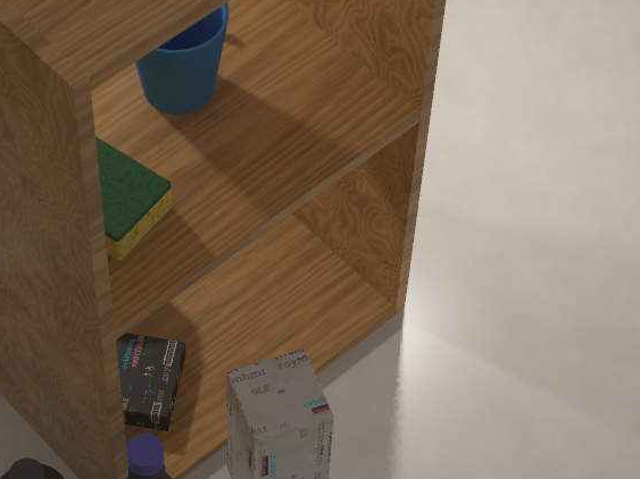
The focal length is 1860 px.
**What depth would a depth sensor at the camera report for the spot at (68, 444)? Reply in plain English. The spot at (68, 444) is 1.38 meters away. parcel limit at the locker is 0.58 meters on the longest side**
The camera is separated from the spot at (68, 444) by 1.38 meters.

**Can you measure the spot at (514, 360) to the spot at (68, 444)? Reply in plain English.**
Measured point to point, the spot at (514, 360) and the spot at (68, 444) are 0.36 meters apart.

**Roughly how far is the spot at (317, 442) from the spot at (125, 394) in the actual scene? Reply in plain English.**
The Euclidean distance from the spot at (317, 442) to the spot at (125, 394) measures 0.19 meters.

